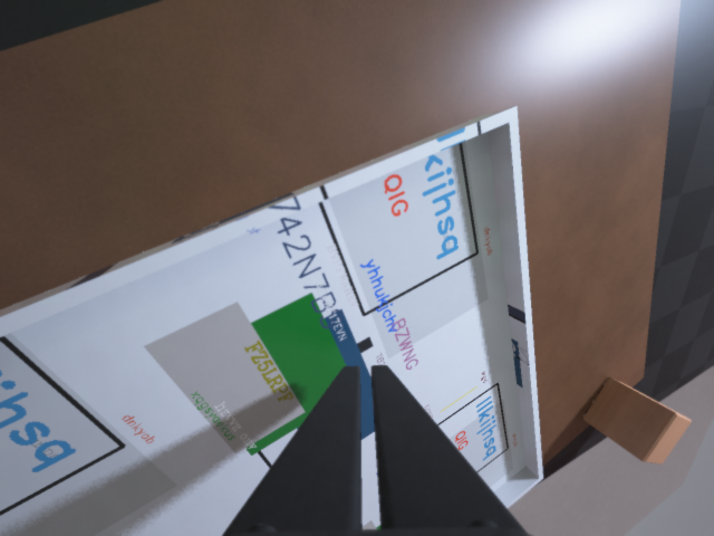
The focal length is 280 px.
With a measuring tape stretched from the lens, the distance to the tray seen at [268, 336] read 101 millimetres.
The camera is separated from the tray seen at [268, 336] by 101 millimetres.
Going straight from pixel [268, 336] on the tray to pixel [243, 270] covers 26 millimetres.
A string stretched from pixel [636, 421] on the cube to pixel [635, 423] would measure 2 millimetres.
